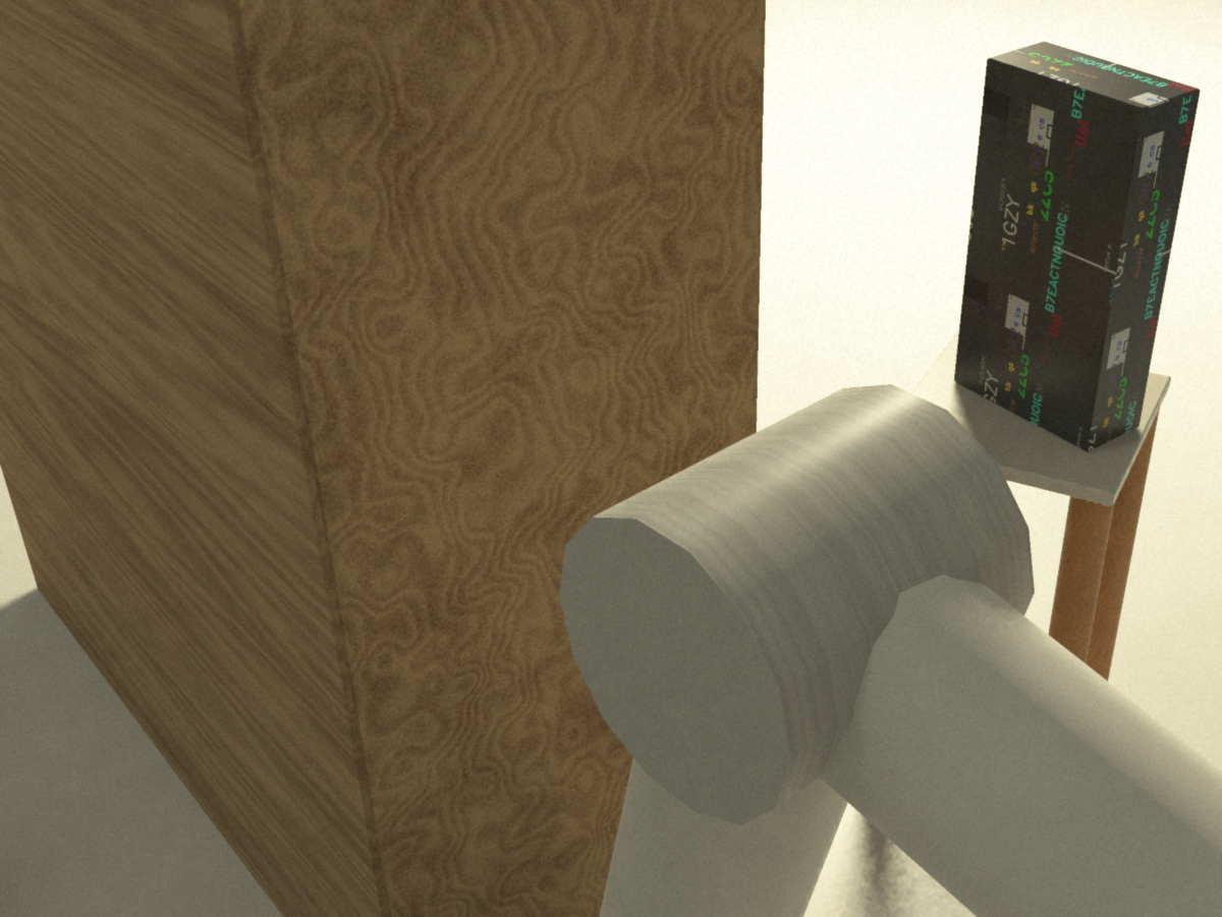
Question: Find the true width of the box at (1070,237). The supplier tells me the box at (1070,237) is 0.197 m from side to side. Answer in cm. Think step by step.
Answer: Real size = 19.7 cm (as stated)
So the width is 19.7 cm.
